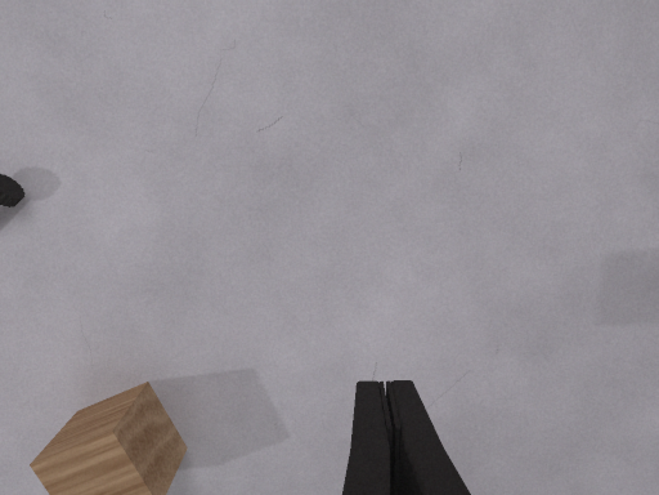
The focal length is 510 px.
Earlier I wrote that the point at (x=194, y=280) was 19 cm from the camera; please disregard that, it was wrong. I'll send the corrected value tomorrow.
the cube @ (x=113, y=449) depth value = 14.1 cm
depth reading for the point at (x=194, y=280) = 15.6 cm
